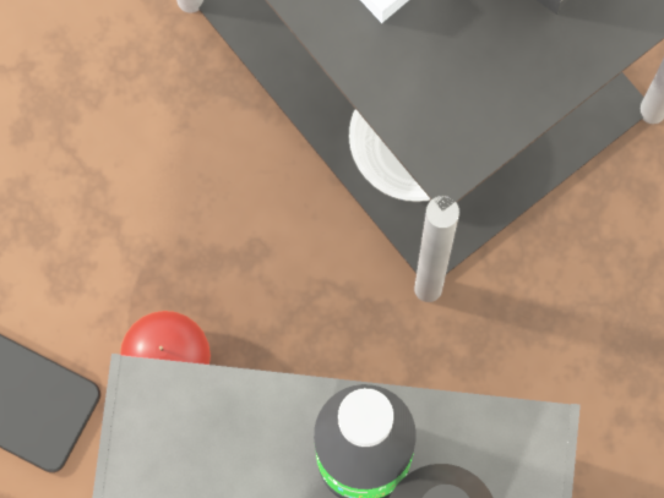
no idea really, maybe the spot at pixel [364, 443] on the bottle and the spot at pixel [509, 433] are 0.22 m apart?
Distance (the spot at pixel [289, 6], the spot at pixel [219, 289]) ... 0.33 m.
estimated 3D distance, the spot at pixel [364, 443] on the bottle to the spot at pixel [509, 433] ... 0.25 m.
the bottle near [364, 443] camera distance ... 1.21 m.
